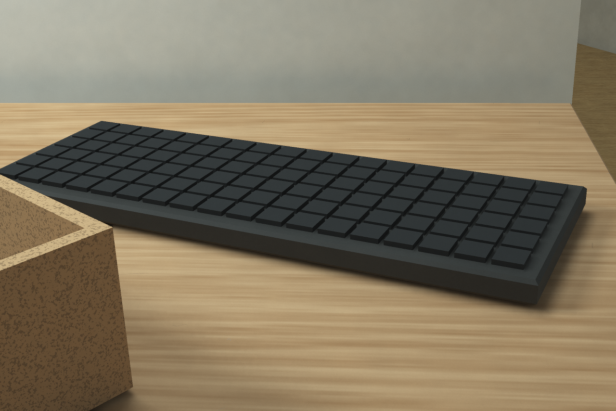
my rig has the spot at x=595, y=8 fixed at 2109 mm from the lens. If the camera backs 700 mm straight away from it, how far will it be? 2809 mm
